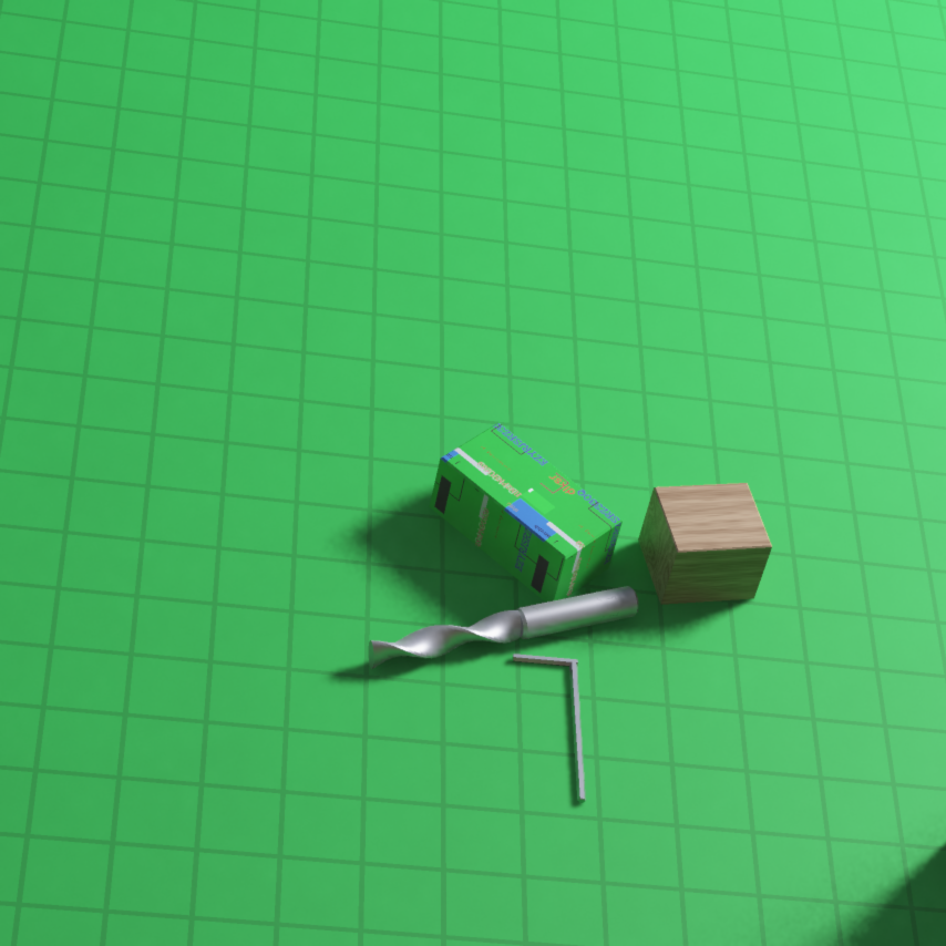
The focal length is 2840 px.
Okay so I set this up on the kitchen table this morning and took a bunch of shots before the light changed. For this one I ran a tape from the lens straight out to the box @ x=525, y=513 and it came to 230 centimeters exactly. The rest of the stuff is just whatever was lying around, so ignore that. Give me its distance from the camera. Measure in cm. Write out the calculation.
Distance from the camera = 230.0 cm (given)
There's nothing to calculate: the depth is 230.0 cm.
